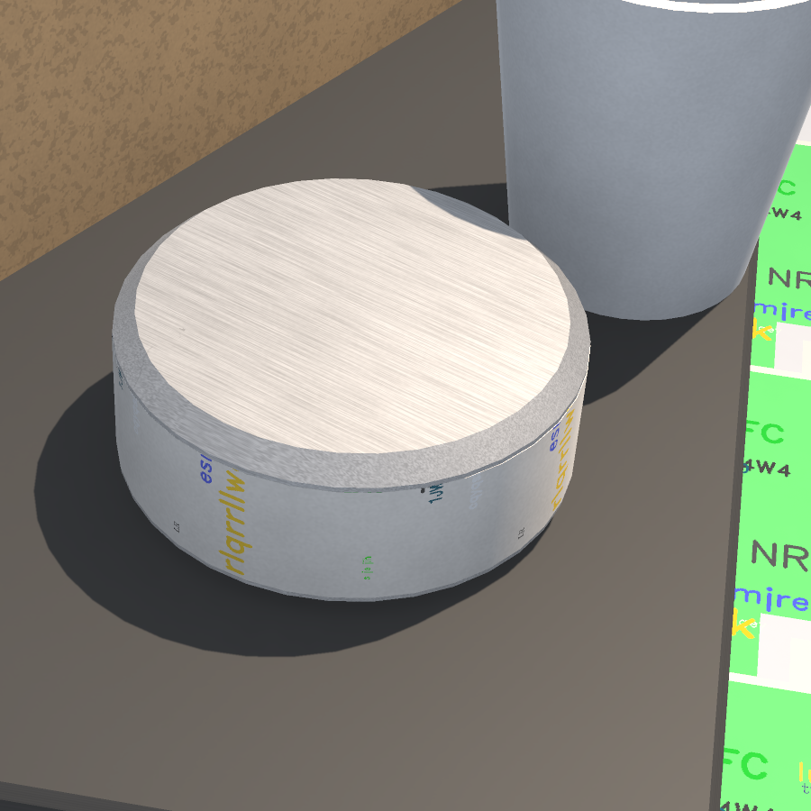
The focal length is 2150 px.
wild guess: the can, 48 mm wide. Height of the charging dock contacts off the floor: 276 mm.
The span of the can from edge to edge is 82 mm.
